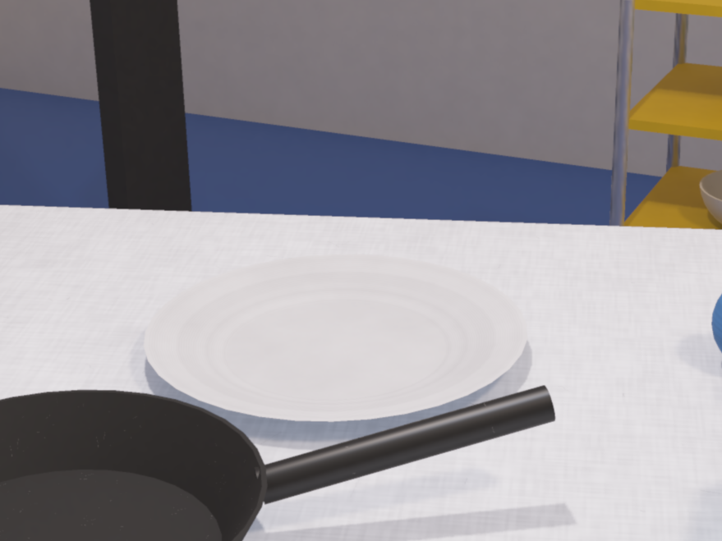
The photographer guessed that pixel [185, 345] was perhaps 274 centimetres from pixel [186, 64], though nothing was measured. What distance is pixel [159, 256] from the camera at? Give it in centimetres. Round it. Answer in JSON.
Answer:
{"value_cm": 126}
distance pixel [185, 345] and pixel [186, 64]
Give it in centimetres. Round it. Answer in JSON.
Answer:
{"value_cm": 353}
